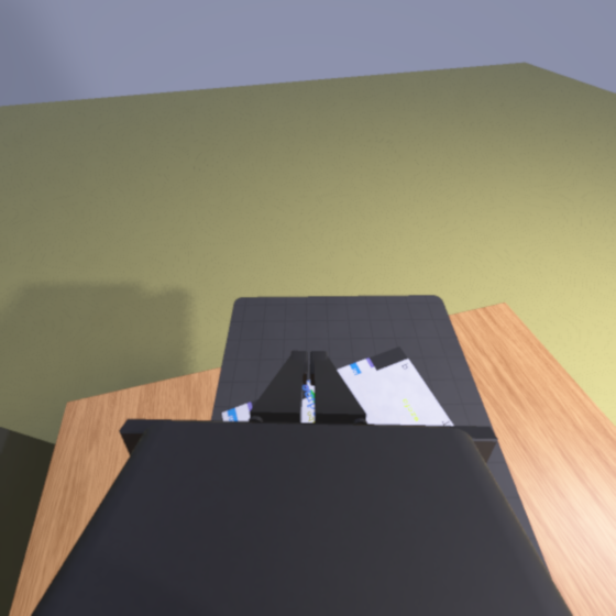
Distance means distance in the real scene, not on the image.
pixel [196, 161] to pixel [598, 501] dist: 281 cm
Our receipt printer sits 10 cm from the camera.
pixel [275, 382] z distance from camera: 11 cm
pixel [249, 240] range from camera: 171 cm
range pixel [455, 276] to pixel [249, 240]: 120 cm
